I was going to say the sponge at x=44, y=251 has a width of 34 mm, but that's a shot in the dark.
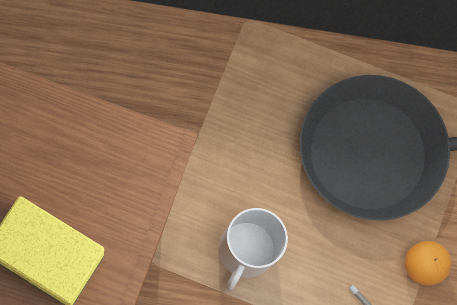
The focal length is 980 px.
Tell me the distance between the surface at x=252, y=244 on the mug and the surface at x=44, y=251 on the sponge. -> 683 mm.
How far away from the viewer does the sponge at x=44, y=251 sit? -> 946 mm.
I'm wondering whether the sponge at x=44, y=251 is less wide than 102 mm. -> Yep.
